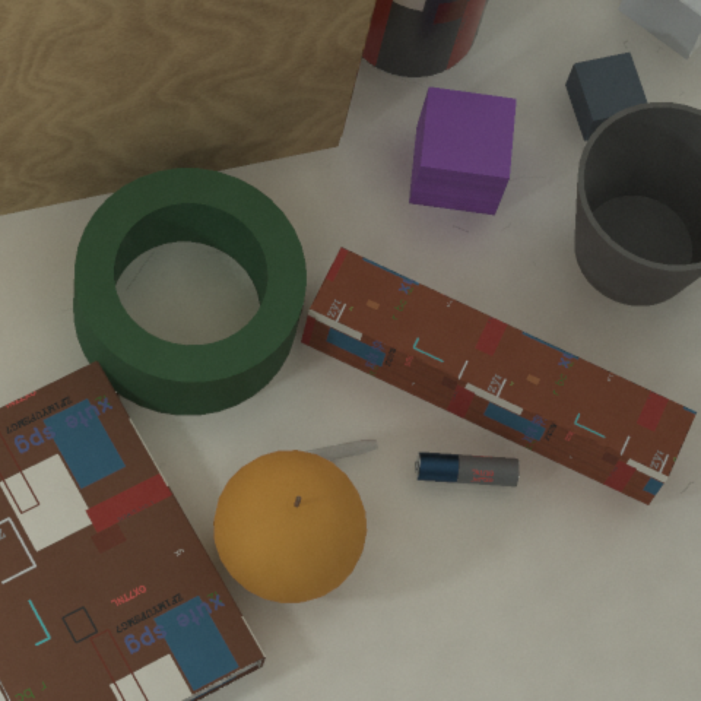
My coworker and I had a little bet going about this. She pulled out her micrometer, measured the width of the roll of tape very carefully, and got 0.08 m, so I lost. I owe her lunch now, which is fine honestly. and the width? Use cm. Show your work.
Real size = 8.0 cm (as stated)
There's nothing to calculate: the width is 8.0 cm.
